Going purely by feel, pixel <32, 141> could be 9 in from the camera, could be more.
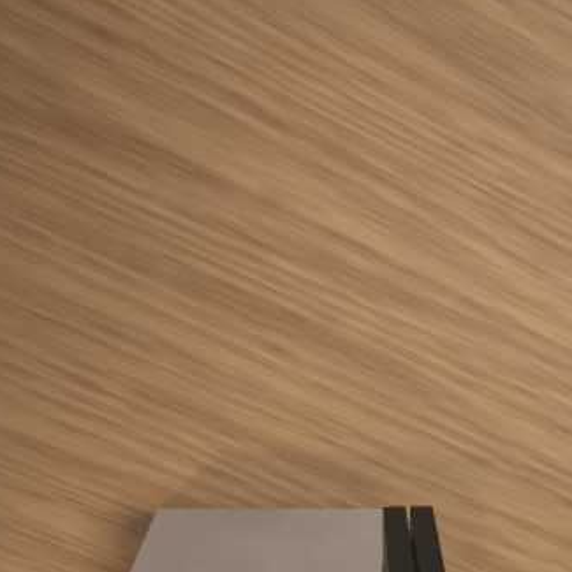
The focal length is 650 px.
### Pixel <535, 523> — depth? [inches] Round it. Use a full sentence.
Relative to the camera, pixel <535, 523> sits at a depth of 12 in.

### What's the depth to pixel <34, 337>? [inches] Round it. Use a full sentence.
Along the camera's viewing axis, pixel <34, 337> is 11 in out.

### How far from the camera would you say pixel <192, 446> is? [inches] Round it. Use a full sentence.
The z-distance from the camera to pixel <192, 446> is 12 in.

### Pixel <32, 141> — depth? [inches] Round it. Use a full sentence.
Along the camera's viewing axis, pixel <32, 141> is 10 in out.

